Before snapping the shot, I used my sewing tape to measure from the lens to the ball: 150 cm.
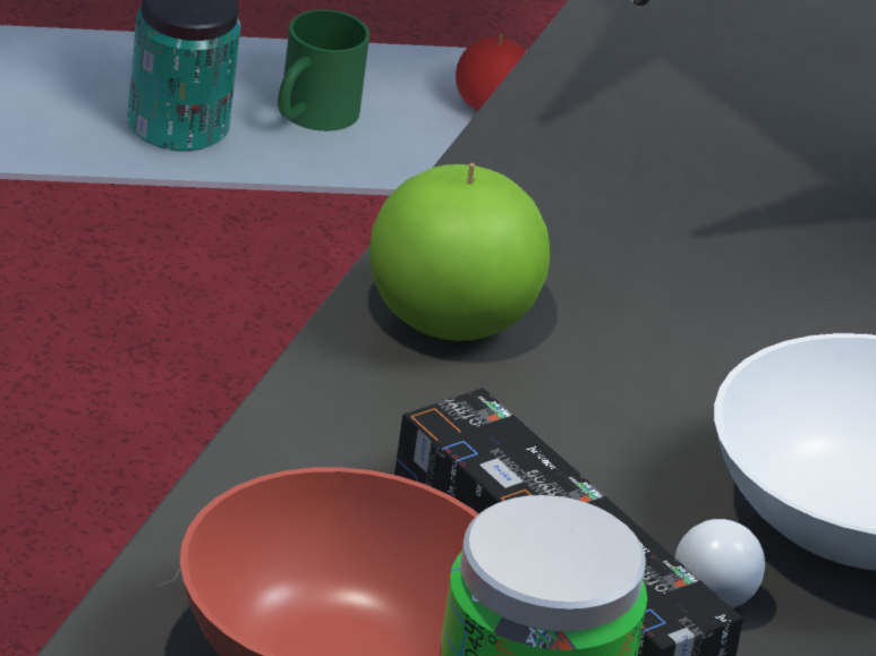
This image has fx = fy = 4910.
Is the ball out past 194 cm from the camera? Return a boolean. False
